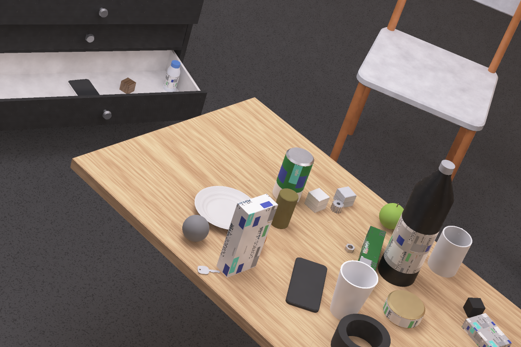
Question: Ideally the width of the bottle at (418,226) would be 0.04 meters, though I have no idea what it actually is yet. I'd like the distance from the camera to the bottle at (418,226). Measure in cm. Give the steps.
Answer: True size ≈ 8.6 cm
Edge pixels: (402, 213), (438, 231)
Size in the image = √((438 - 402)² + (231 - 213)²) = 40 px
Focal length ≈ 1030 px
Distance from the camera = focal length × true size / size in the image = 1030 × 8.6 / 40 = 221.4 cm
